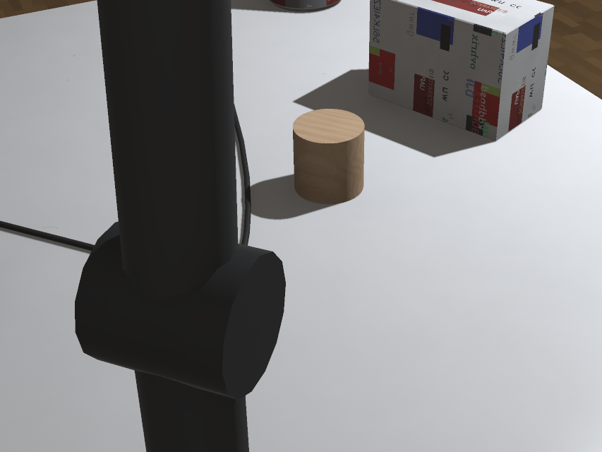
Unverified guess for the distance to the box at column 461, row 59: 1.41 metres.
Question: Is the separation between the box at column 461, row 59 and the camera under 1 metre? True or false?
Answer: True

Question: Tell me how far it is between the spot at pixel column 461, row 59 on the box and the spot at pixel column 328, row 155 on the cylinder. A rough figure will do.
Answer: 0.14 metres

